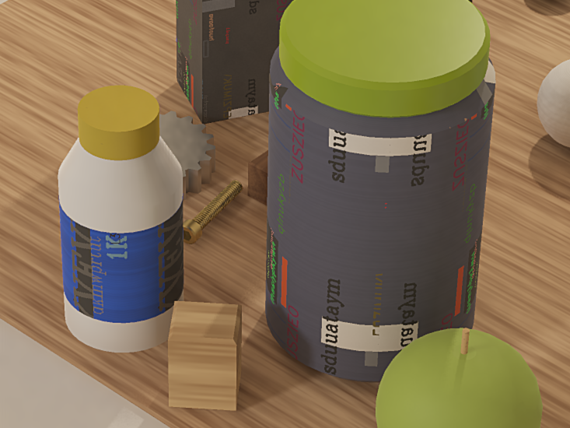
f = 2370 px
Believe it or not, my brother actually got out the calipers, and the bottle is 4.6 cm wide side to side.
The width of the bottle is 4.6 cm.
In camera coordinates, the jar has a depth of 83.9 cm.
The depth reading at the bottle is 87.7 cm.
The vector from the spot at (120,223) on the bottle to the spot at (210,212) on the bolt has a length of 10.4 cm.
